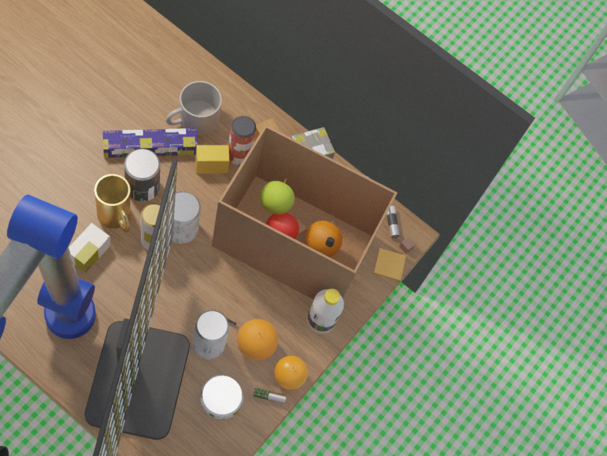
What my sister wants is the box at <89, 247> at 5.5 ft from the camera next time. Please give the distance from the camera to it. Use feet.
The z-distance from the camera to the box at <89, 247> is 6.9 ft.
